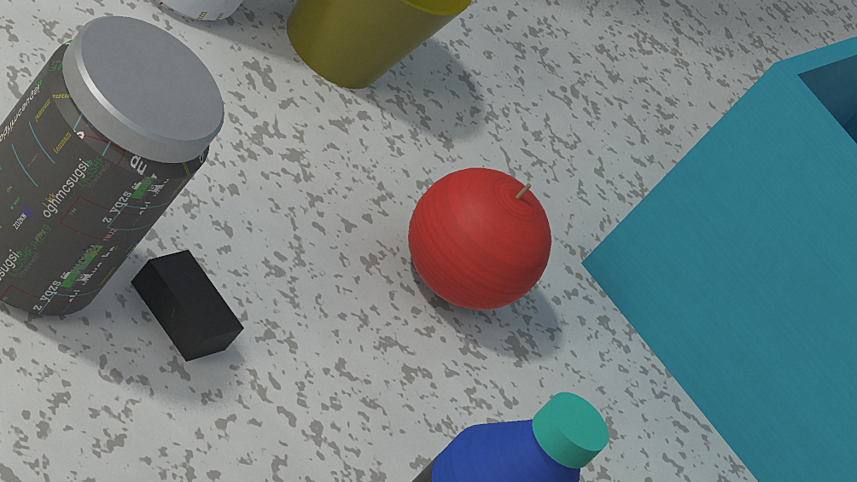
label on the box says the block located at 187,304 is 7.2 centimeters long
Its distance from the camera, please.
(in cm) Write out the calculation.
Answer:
True span = 7.2 cm (your figure)
Edges: (154, 259), (219, 351)
Span in pixels = √((219 − 154)² + (351 − 259)²) = 113 px
Focal length ≈ 2740 px
Depth = focal length × true span / span in pixels = 2740 × 7.2 / 113 = 174.6 cm
